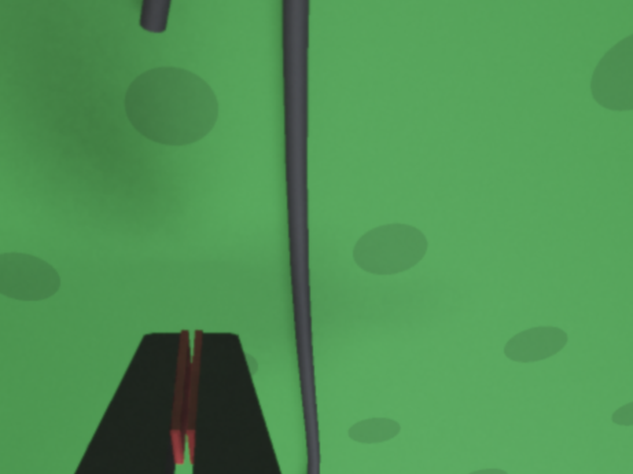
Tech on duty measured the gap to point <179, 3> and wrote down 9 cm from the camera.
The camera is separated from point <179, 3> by 9 cm.
